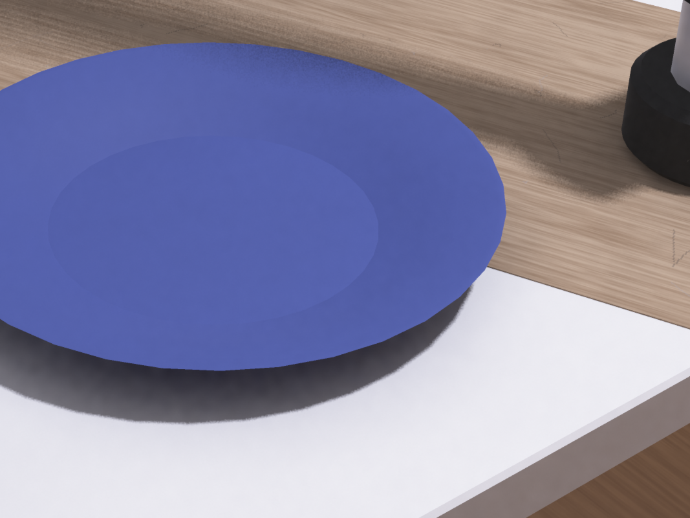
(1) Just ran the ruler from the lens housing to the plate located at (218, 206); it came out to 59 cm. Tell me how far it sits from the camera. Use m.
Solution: 0.59 metres.
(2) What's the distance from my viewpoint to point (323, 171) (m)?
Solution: 0.609 metres.
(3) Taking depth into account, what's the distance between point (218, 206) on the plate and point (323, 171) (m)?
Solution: I get 0.04 metres.
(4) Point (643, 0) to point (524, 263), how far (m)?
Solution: It comes to 0.189 metres.
